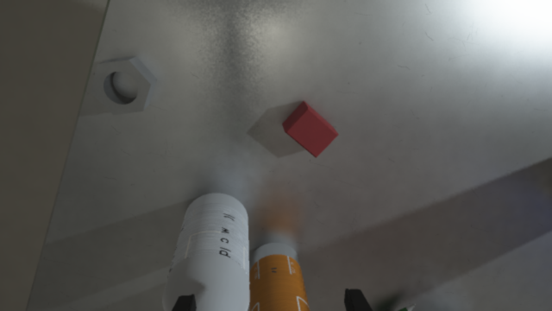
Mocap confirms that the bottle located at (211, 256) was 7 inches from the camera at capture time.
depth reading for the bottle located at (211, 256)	7 inches
